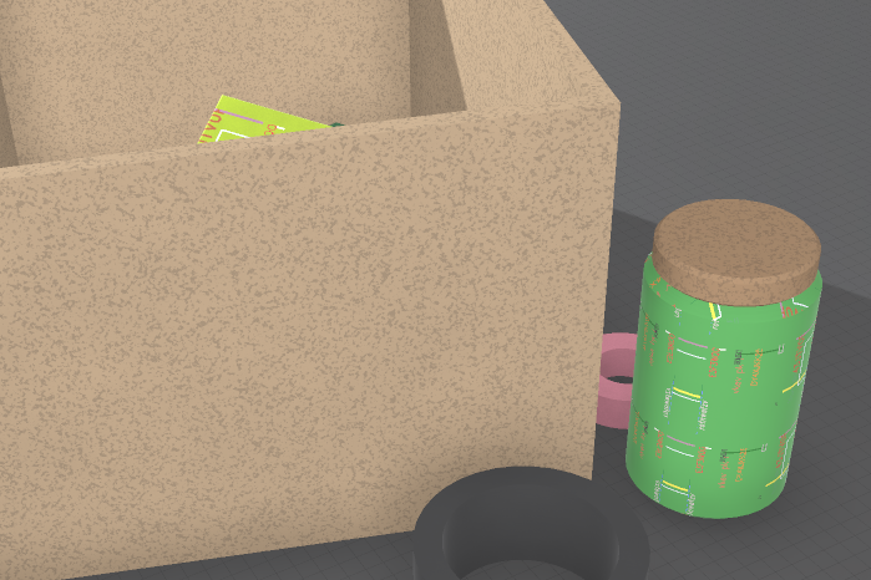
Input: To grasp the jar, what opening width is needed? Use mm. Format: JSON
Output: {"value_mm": 75}
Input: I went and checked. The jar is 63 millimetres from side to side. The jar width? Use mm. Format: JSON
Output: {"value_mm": 63}
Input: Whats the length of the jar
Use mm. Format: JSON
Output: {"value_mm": 128}
